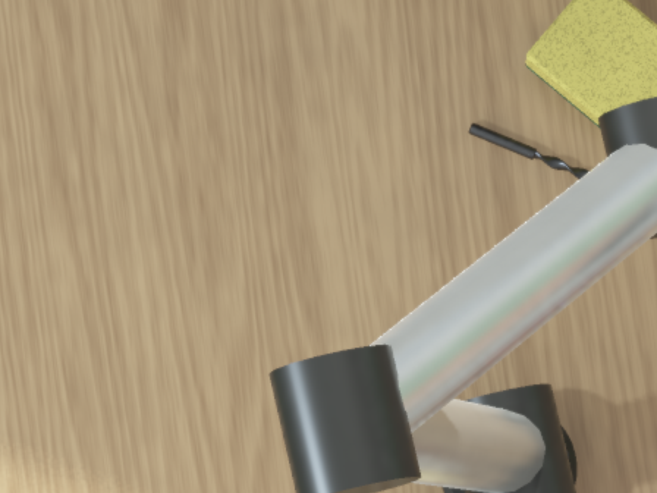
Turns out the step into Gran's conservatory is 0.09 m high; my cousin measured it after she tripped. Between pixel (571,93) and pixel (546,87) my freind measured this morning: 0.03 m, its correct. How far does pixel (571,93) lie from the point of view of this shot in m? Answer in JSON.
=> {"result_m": 2.43}
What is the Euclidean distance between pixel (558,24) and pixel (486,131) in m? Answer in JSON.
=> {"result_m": 0.06}
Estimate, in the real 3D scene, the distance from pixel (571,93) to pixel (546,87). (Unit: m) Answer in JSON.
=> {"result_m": 0.03}
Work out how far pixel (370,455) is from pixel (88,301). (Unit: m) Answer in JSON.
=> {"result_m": 0.49}
